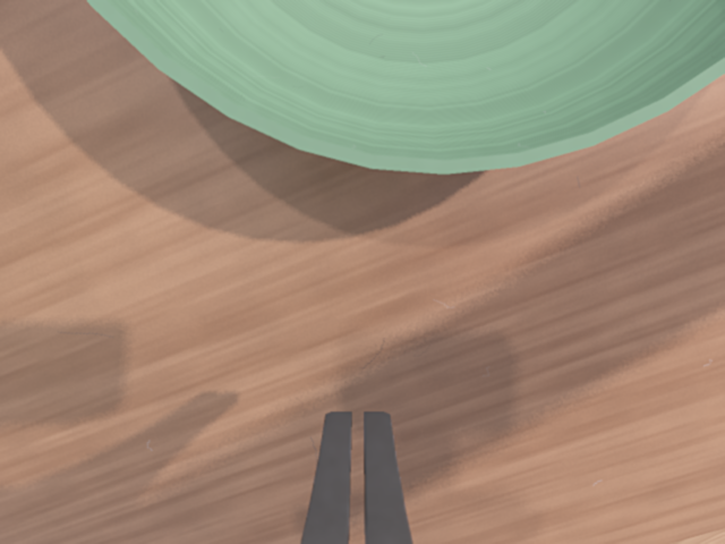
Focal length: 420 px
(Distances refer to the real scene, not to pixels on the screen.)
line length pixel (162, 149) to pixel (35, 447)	14.4 centimetres
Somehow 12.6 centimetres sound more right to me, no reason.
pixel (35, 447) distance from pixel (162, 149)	14.4 centimetres
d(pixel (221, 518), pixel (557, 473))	15.4 centimetres
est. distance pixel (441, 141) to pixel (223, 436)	15 centimetres
